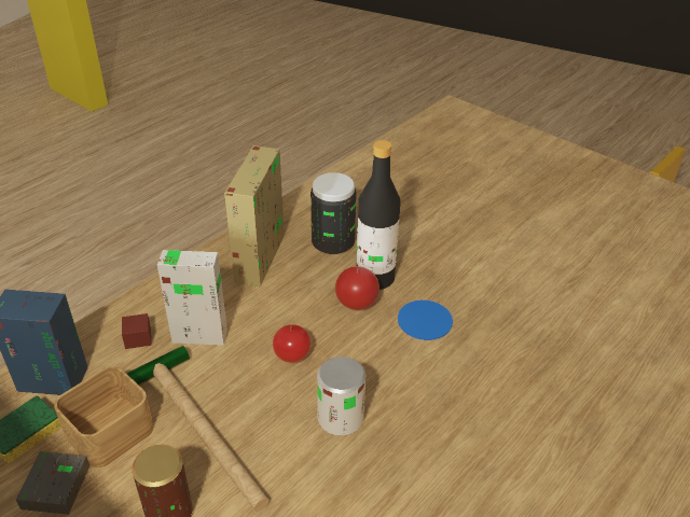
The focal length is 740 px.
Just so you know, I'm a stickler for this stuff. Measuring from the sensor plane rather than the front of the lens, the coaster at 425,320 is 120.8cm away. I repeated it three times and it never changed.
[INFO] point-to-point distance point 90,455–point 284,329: 32.1cm
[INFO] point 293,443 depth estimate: 102.5cm
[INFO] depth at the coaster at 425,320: 120.8cm
